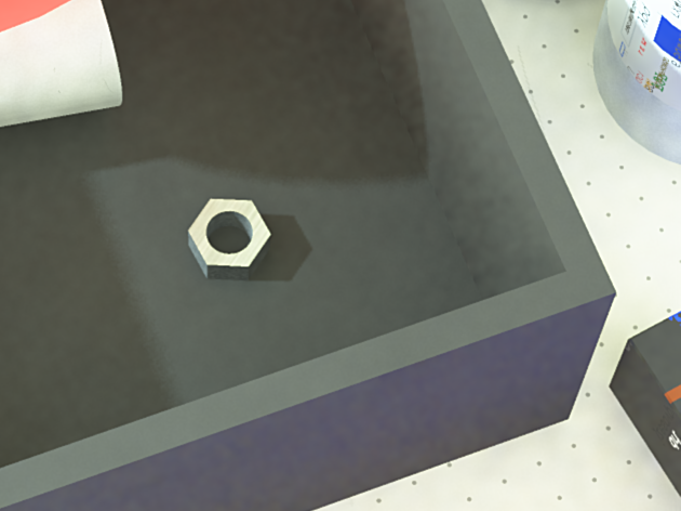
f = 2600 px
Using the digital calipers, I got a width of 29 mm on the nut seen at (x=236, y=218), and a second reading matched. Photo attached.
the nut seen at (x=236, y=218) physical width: 29 mm.
